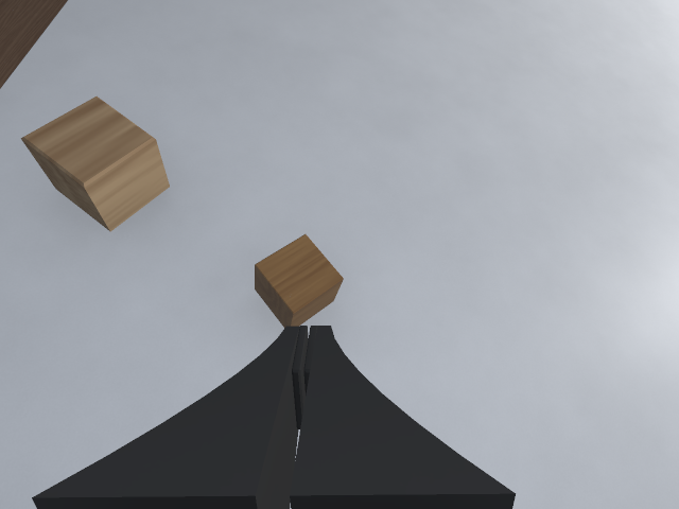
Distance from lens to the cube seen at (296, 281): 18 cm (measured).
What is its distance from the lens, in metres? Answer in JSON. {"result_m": 0.18}
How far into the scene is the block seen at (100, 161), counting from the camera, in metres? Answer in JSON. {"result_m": 0.18}
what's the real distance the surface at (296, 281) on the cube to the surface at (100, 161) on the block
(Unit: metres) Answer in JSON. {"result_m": 0.1}
